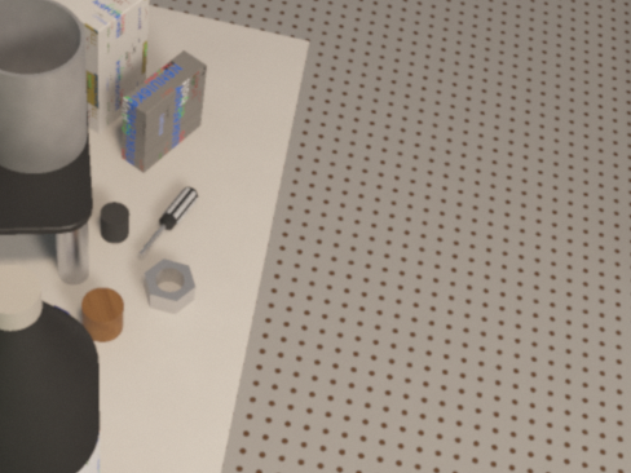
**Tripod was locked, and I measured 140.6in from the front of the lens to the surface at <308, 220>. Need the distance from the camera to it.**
140.6in

